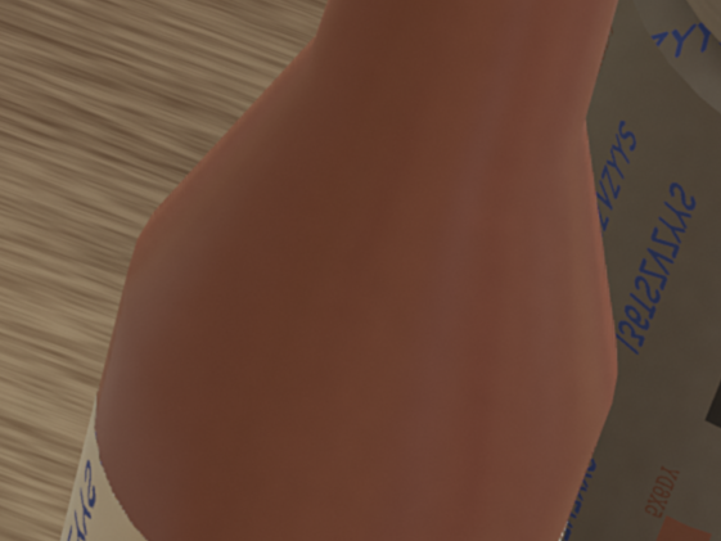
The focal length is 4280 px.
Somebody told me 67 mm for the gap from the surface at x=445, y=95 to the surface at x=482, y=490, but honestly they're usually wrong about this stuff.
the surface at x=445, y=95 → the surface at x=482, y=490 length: 54 mm
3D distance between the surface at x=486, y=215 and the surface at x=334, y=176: 17 mm
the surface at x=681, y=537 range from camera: 645 mm
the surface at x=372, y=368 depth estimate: 482 mm
